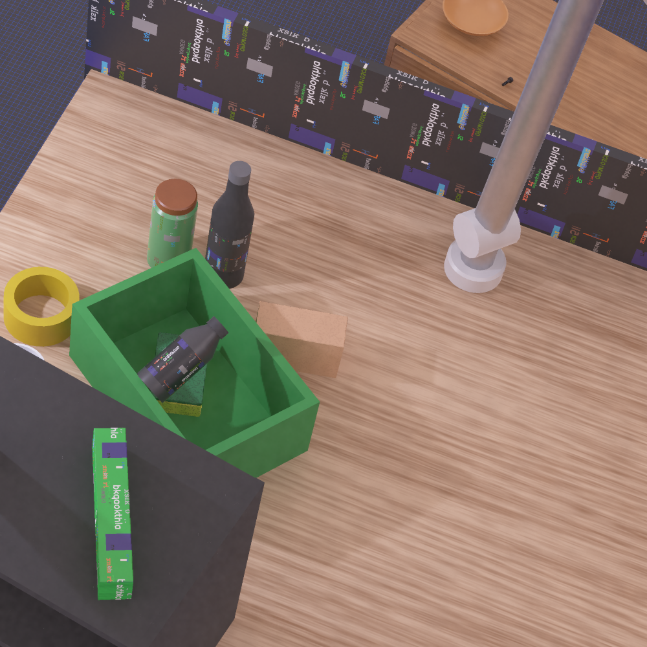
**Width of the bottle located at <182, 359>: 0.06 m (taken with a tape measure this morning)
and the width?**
0.06 m

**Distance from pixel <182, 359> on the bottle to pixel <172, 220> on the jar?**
Straight line: 0.29 m.

